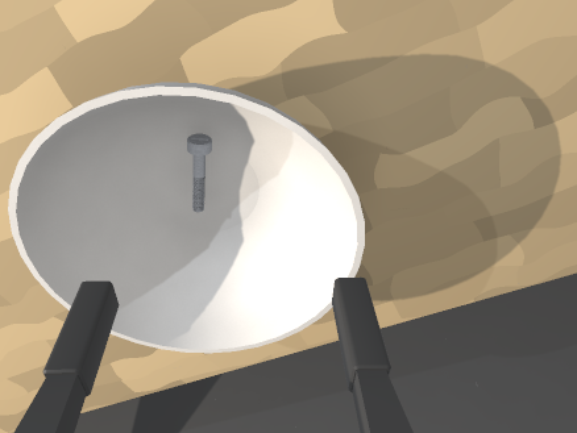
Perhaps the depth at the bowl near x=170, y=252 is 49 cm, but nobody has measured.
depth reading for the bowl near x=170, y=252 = 23 cm
